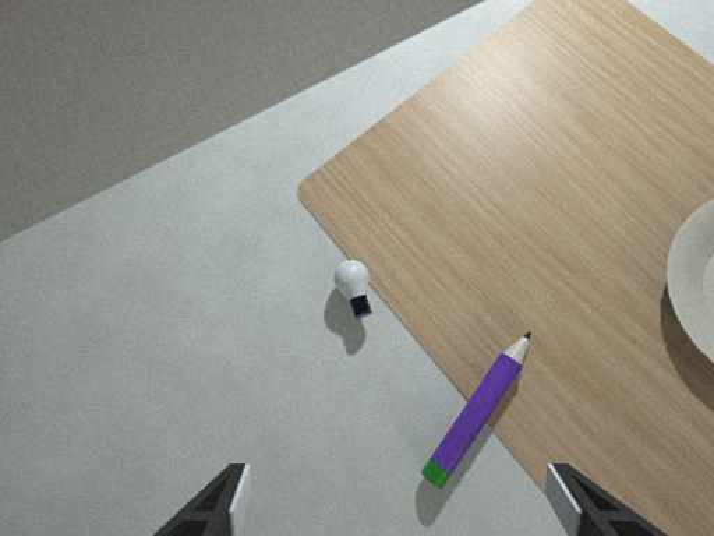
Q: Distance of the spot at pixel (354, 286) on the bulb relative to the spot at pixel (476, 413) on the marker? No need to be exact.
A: From the spot at pixel (476, 413) on the marker to the spot at pixel (354, 286) on the bulb it is 12 centimeters.
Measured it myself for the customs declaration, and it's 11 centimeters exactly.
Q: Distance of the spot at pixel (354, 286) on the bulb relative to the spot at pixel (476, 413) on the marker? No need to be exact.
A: The direct distance between the spot at pixel (476, 413) on the marker and the spot at pixel (354, 286) on the bulb works out to 11 centimeters.
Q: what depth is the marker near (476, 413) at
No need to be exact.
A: The camera is separated from the marker near (476, 413) by 29 centimeters.
